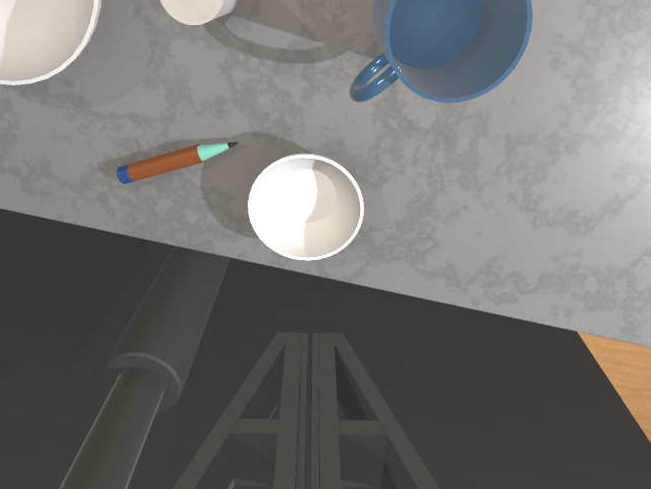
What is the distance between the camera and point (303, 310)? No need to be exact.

About 93 cm.

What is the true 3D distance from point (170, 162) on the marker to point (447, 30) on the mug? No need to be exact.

About 26 cm.

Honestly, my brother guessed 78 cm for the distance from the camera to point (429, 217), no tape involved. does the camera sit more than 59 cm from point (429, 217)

No.

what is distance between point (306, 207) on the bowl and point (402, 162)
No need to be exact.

About 10 cm.

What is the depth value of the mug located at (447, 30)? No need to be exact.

About 41 cm.

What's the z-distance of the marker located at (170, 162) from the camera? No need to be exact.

About 46 cm.

